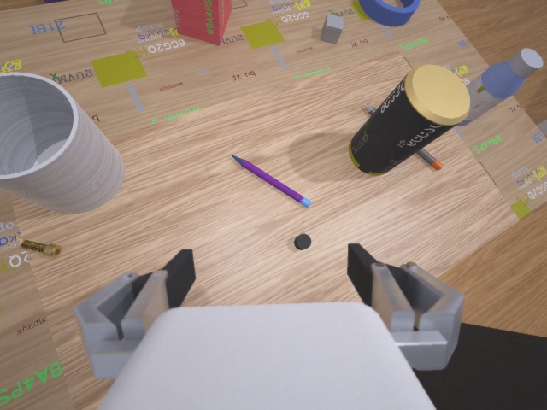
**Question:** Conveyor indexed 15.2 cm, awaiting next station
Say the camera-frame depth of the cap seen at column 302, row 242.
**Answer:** Around 27.9 cm

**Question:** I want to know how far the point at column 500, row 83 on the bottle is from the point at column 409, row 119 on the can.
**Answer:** Around 19.5 cm

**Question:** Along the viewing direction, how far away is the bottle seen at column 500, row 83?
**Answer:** Around 31.5 cm

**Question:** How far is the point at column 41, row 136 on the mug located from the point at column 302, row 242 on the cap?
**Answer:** Around 29 cm

